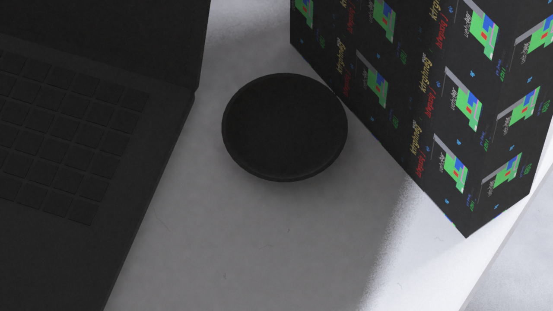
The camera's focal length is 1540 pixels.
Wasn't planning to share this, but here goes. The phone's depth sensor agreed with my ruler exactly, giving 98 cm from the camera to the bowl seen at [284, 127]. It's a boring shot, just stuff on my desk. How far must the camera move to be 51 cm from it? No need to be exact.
That would be 47 cm.
